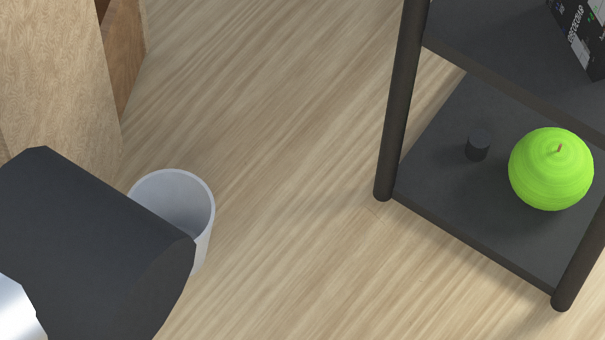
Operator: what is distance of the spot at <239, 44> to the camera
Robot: 1199 mm.
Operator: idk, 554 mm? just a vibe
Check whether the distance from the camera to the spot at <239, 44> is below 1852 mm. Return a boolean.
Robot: True
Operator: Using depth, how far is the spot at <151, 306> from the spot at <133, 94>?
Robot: 517 mm.
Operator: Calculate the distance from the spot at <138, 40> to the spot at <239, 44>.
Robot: 101 mm.
